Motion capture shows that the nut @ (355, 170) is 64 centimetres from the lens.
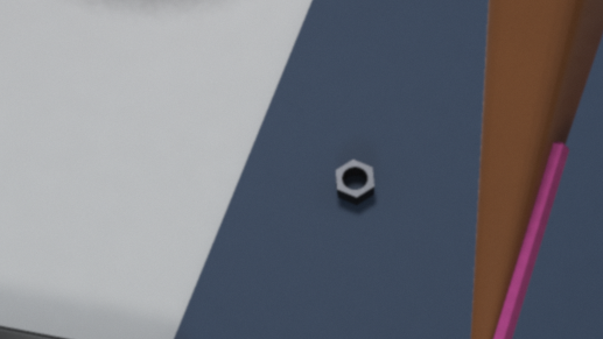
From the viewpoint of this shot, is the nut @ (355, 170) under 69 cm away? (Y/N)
Y
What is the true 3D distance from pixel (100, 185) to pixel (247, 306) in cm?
4.3 cm
